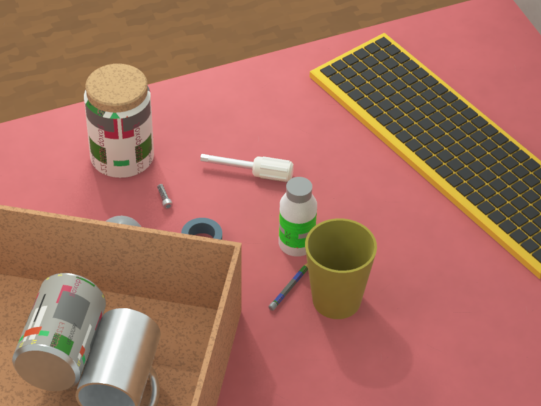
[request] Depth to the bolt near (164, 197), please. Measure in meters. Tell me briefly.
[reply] Roughly 1.84 meters.
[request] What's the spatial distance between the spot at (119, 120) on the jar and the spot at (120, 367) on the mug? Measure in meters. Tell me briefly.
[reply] roughly 0.36 meters
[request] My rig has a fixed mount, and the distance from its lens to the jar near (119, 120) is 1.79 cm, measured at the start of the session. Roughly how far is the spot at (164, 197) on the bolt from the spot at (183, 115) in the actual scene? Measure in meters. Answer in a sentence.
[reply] I get 0.16 meters.
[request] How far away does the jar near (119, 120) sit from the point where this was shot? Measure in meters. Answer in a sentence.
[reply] Roughly 1.79 meters. The 1.79 cm figure must have the wrong number or unit.
